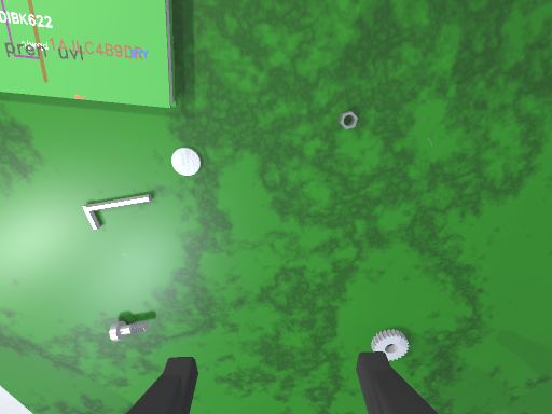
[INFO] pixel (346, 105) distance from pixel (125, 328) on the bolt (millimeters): 243
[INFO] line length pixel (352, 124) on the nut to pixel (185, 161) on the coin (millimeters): 111
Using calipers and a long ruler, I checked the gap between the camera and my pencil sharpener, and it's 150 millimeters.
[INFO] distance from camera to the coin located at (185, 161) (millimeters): 191
